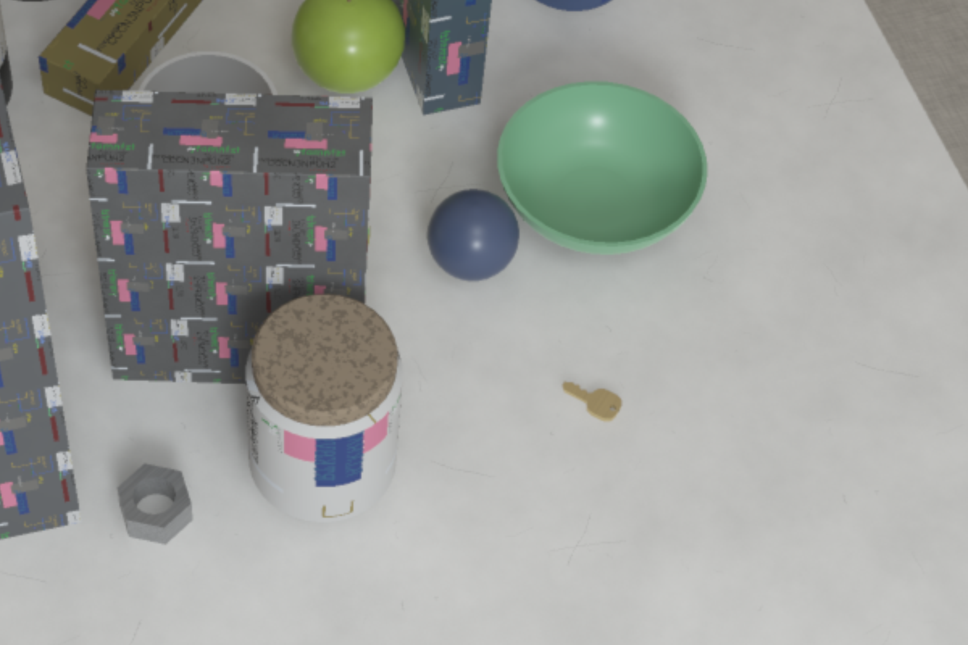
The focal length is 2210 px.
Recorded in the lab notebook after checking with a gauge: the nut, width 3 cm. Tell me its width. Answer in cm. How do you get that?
True span = 3.0 cm, as given
There's nothing to calculate: the width is 3.0 cm.
